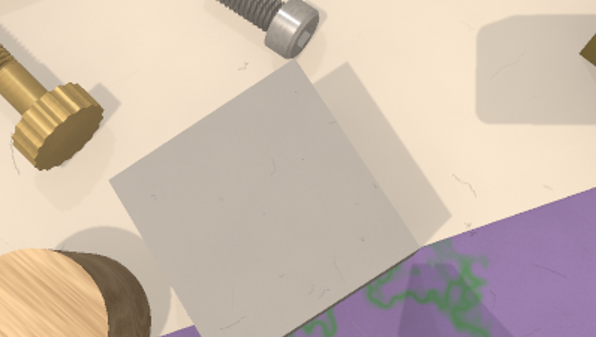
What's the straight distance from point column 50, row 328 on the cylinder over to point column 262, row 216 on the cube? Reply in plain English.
Around 7.1 cm.
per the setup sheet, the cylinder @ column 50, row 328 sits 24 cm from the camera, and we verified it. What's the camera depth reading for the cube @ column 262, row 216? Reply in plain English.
22.2 cm from the camera.
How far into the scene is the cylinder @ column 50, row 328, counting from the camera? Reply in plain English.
That's 24 cm.
